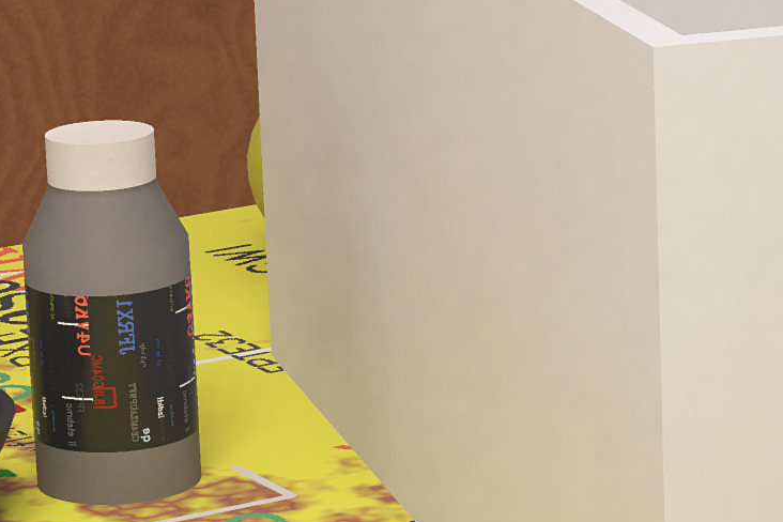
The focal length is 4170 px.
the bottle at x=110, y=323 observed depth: 113 cm
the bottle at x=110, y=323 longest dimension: 11 cm
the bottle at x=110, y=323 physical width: 5 cm
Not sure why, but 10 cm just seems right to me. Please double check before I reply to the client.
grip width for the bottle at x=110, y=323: 5 cm
